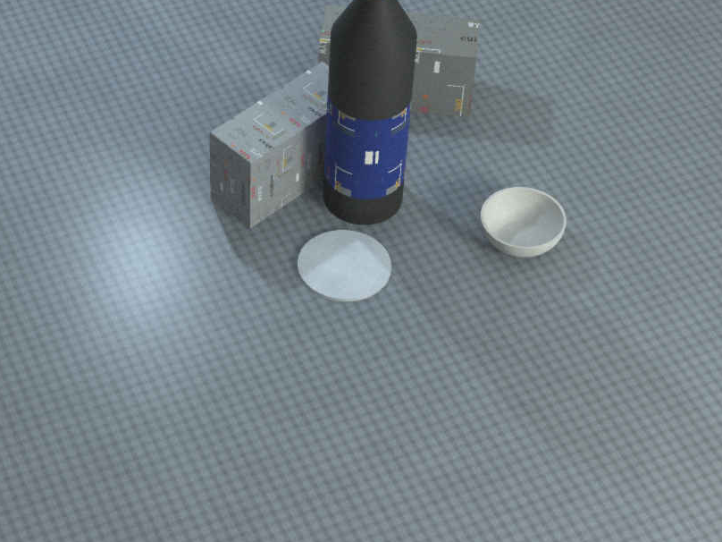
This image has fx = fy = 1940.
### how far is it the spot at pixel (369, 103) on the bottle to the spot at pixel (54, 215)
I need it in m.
approx 0.38 m

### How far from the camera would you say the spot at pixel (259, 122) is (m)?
Its depth is about 2.06 m.

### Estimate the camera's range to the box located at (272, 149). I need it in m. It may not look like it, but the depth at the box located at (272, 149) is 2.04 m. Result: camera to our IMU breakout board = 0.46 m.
Based on your figure, 2.04 m.

